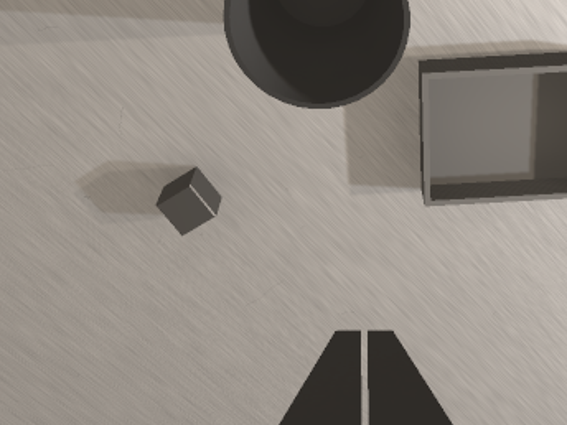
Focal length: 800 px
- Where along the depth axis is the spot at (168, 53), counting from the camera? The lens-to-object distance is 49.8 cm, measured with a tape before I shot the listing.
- 49.8 cm
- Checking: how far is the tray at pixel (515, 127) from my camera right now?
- 50.2 cm
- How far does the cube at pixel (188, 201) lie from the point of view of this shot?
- 51.7 cm
